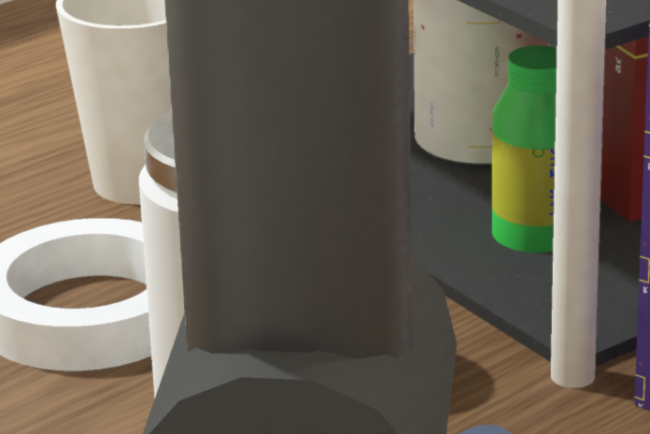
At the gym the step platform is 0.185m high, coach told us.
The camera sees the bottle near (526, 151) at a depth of 1.08m.
